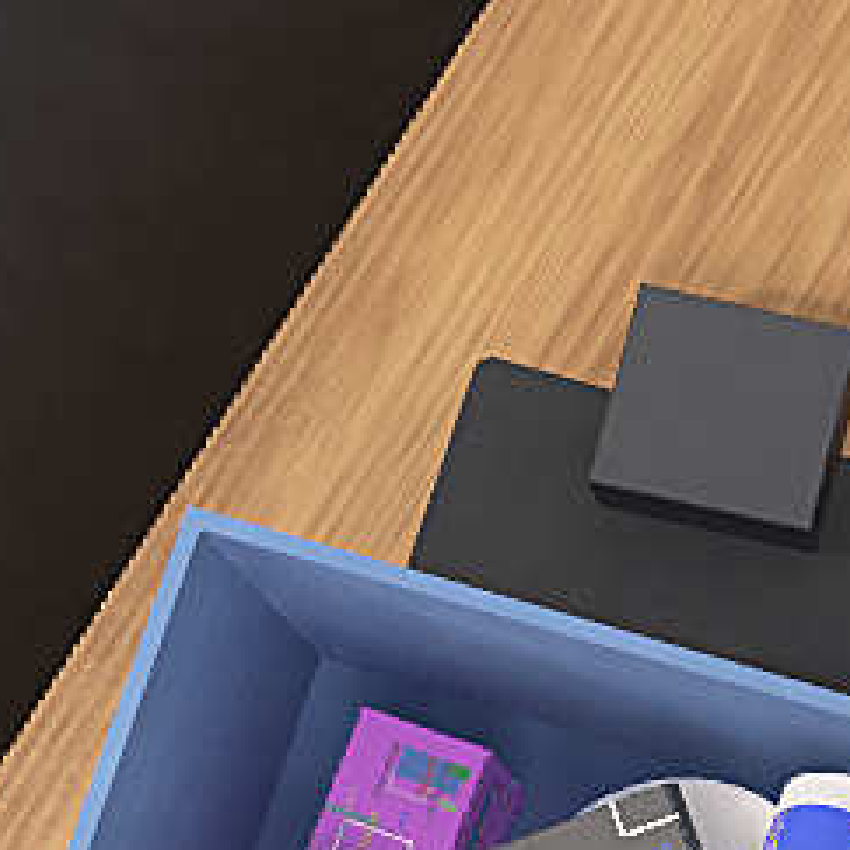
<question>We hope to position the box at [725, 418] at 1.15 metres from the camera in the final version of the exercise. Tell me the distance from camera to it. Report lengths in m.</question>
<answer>1.45</answer>
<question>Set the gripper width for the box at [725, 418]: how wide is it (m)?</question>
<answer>0.11</answer>
